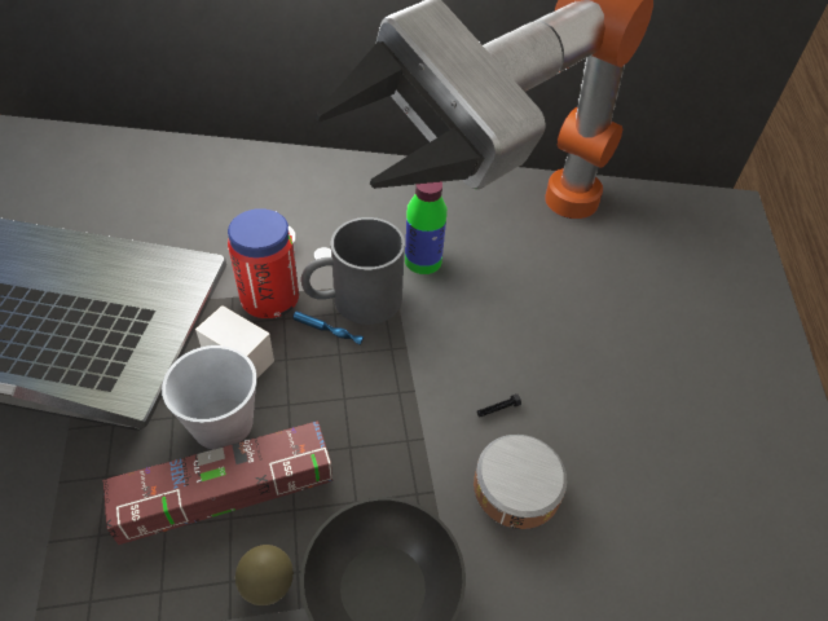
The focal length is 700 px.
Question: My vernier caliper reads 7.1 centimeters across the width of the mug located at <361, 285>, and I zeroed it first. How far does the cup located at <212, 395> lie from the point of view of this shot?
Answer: Approx. 56 centimeters

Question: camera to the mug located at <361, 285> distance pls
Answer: Approx. 58.6 centimeters

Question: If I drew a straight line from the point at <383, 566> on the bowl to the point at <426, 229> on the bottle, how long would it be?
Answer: Approx. 28.8 centimeters

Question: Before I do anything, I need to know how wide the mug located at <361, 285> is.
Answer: 7.1 centimeters

